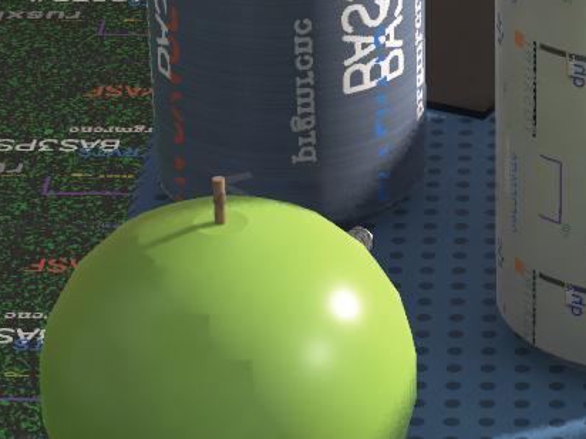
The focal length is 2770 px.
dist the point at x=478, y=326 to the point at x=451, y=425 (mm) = 47
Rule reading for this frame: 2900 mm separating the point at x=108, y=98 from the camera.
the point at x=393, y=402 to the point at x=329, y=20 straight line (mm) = 154
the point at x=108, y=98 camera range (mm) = 2900
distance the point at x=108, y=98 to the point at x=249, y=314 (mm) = 2355
